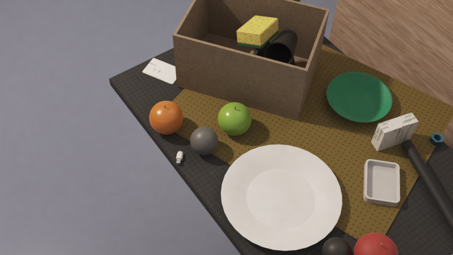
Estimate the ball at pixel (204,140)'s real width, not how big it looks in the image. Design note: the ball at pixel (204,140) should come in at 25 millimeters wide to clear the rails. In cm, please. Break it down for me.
Depth ≈ 120.7 cm
Endpoints: (190, 140), (218, 140)
Size in the image = 218 − 190 = 28 px
Focal length ≈ 570 px
True size = depth × size in the image / focal length = 120.7 × 28 / 570 = 5.9 cm
